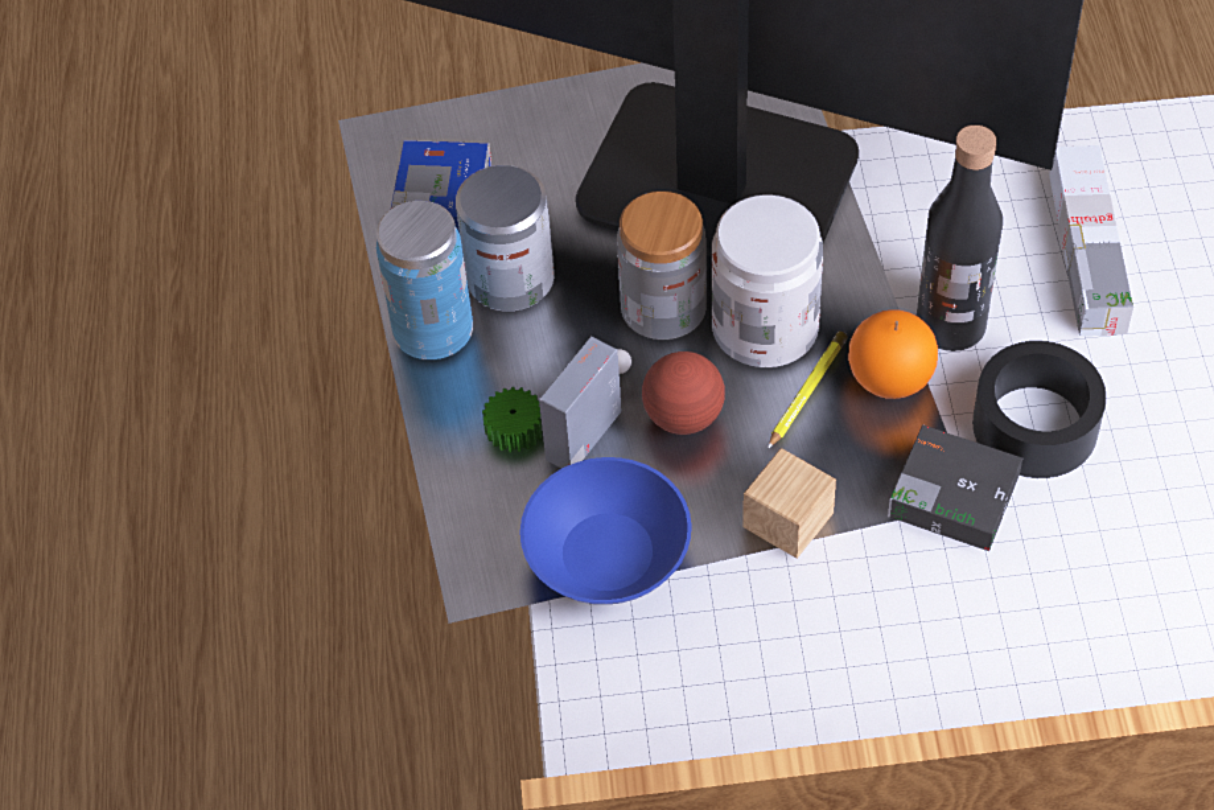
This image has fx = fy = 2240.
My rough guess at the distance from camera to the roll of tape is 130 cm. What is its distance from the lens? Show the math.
True span ~ 10.1 cm
Edge pixels: (977, 393), (1101, 425)
Span in pixels = sqrt((1101 - 977)**2 + (425 - 393)**2) = 128 px
Distance from the camera = focal length * true span / span in pixels = 2240 * 10.1 / 128 = 176.8 cm
